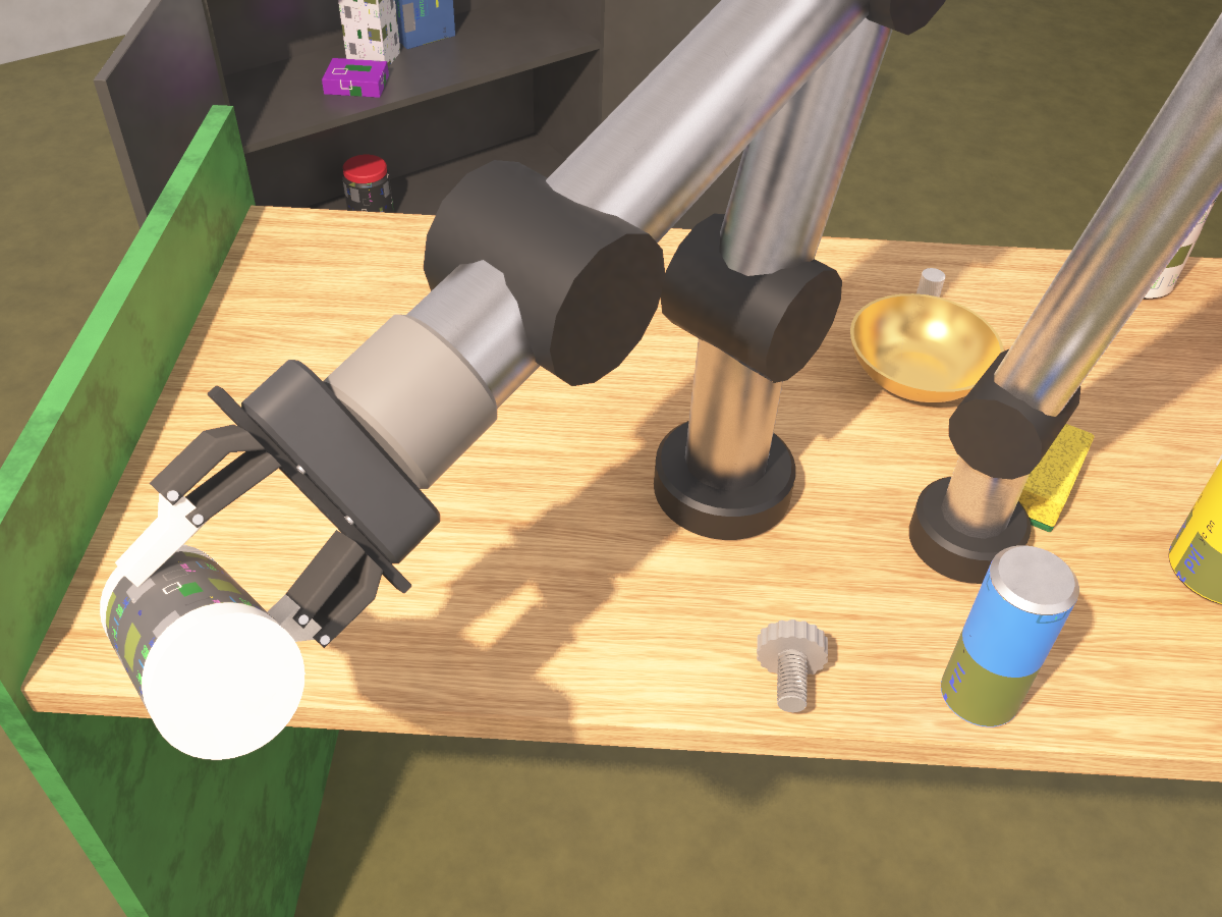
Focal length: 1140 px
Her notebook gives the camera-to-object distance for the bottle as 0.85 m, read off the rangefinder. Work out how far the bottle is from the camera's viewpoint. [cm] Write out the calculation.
Depth = 85.0 cm (as stated)
There's nothing to calculate: the depth is 85.0 cm.
